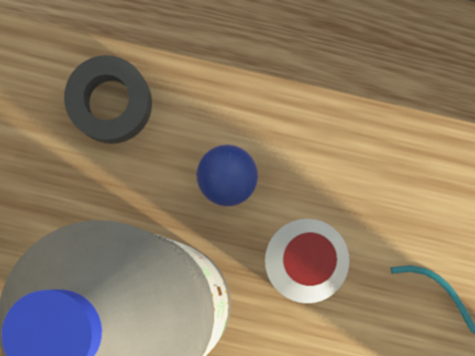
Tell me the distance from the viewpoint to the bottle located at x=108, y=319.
0.29 m.

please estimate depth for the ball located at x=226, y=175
0.534 m.

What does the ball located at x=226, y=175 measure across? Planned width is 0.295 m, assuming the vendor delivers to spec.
0.042 m.

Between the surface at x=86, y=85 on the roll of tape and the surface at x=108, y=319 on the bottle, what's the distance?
0.315 m.

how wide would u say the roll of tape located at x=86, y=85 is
0.062 m.

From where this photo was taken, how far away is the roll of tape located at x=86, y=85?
0.558 m.

